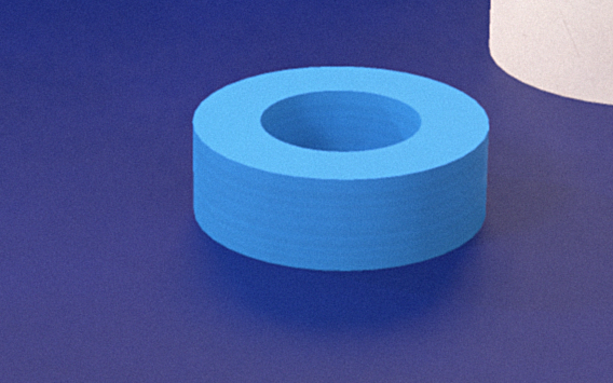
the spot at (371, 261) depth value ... 52.5 centimetres
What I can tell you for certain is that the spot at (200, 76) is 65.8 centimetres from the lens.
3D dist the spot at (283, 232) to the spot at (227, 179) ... 1.6 centimetres
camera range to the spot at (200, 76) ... 65.8 centimetres
